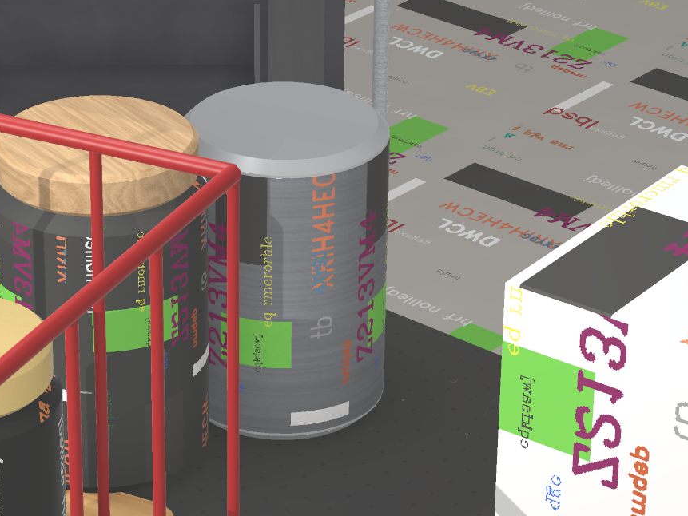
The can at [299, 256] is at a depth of 102.1 cm.
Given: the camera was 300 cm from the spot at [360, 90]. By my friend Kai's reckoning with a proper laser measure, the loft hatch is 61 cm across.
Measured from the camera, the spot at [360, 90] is 300 cm away.
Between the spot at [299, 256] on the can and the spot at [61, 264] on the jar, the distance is 8.9 cm.
